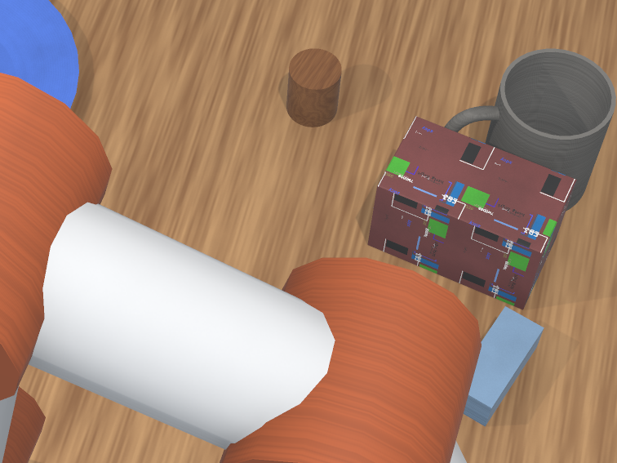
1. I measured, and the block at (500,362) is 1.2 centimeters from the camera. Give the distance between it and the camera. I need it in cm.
That 1.2 centimeters doesn't fit this picture. I'd estimate 100.5 centimeters.
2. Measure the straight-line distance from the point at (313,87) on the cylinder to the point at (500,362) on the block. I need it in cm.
24.4 centimeters
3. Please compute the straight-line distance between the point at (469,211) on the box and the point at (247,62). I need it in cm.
24.6 centimeters
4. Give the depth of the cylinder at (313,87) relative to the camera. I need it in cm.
110 centimeters
